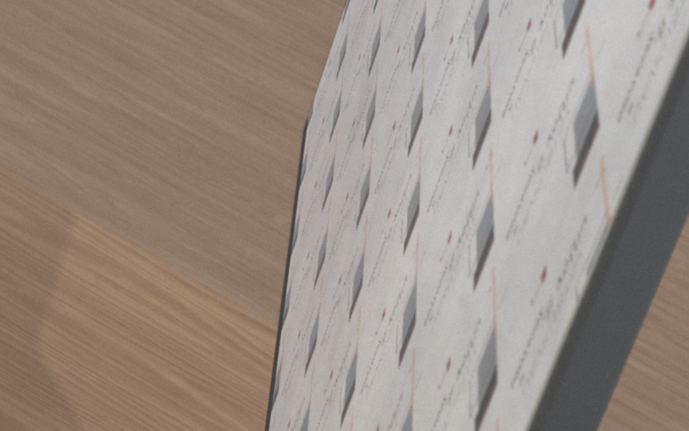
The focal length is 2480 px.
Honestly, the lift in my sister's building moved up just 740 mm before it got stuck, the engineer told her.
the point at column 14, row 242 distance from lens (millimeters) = 1056
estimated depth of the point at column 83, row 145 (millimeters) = 2815
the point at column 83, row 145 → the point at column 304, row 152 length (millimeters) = 1877
